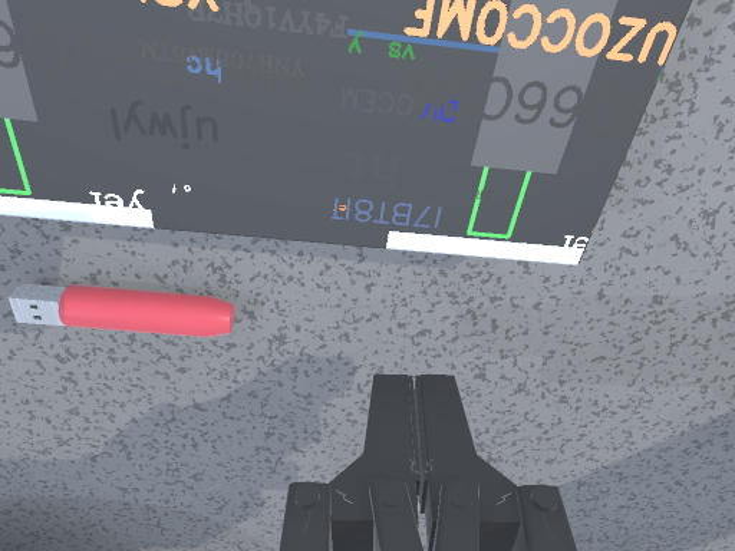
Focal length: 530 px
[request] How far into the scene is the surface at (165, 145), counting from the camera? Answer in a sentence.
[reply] Along the camera's viewing axis, the surface at (165, 145) is 8.9 centimetres out.
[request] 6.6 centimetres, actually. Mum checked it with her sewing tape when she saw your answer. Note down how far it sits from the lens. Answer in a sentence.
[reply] The distance from the camera to the surface at (165, 145) is 6.6 centimetres.
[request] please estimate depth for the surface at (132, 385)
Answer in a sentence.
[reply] The camera is separated from the surface at (132, 385) by 11.9 centimetres.
